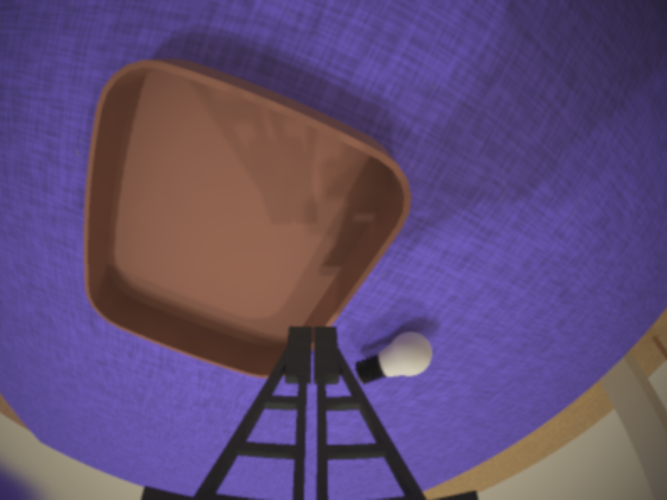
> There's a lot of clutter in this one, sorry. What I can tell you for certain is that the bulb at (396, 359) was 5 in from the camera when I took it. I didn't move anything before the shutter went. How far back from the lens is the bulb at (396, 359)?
5 in
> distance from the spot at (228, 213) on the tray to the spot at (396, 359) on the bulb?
3.5 in
